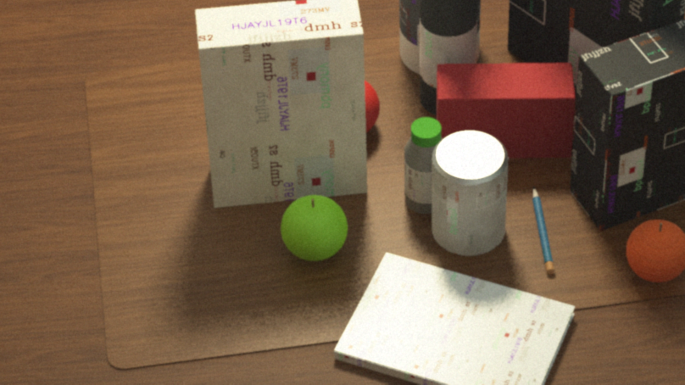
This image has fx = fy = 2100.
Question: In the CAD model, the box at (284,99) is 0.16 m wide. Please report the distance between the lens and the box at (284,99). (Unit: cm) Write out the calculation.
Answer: Physical span = 16.0 cm (given)
Edge pixels: (204, 108), (365, 94)
Span in pixels = √((365 - 204)² + (108 - 94)²) = 162 px
Distance from the camera = focal length × physical span / span in pixels = 2100 × 16.0 / 162 = 207.4 cm
